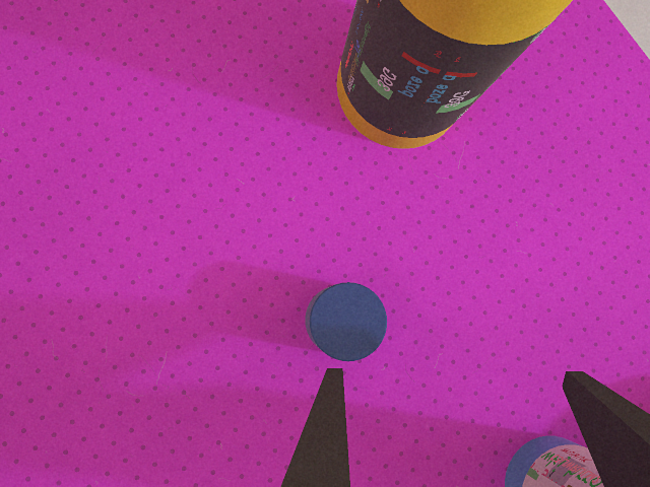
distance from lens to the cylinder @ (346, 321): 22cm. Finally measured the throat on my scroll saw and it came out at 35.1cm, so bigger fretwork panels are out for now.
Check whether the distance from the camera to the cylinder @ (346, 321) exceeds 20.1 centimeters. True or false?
True
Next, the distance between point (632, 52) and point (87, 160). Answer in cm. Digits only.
30.5
